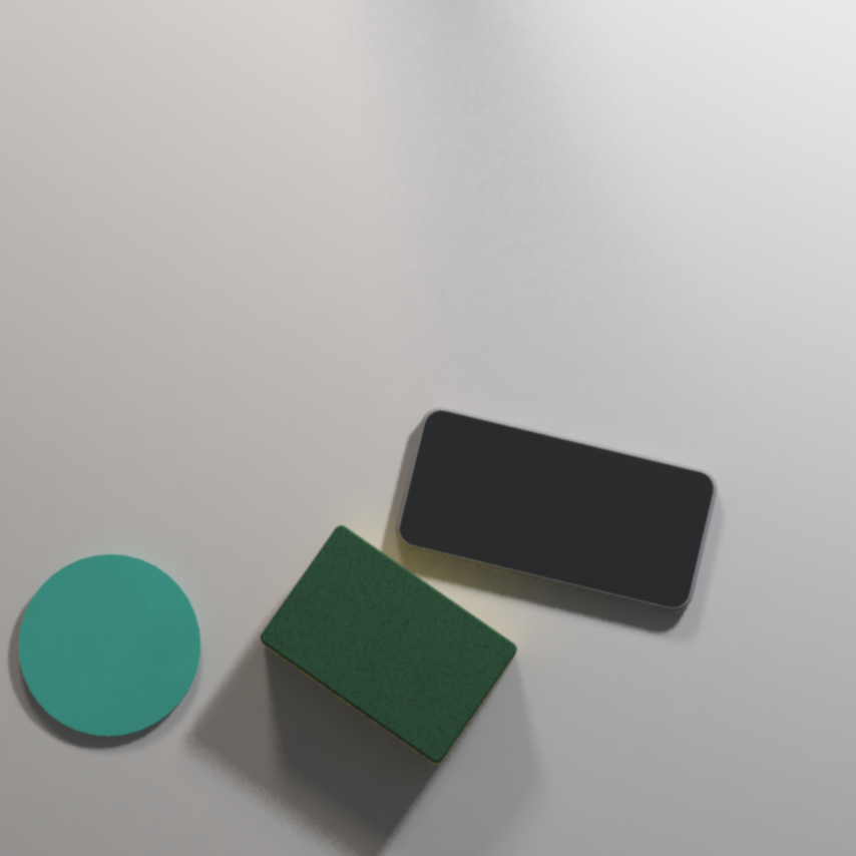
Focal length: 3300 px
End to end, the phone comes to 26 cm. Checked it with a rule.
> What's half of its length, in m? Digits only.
0.13
